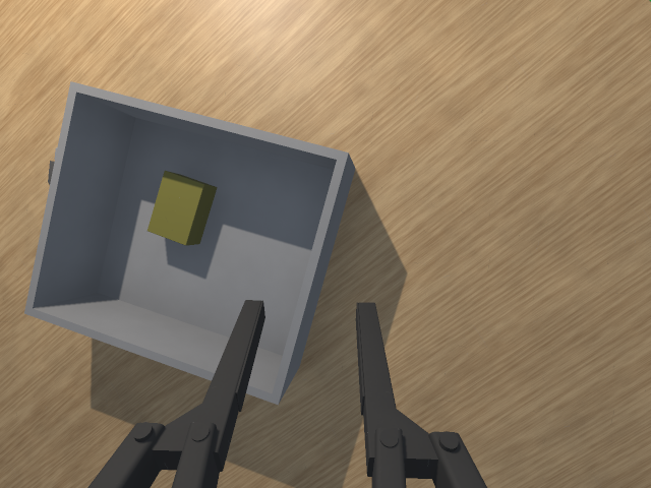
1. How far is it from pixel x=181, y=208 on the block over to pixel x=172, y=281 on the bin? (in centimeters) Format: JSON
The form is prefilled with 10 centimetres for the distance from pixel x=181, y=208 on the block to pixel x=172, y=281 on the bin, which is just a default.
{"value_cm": 7.5}
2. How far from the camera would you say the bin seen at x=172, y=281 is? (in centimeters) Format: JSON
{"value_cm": 33.8}
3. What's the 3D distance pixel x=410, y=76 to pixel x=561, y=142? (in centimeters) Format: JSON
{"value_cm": 13.1}
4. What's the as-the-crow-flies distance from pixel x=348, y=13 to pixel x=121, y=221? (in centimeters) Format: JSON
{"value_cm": 27.6}
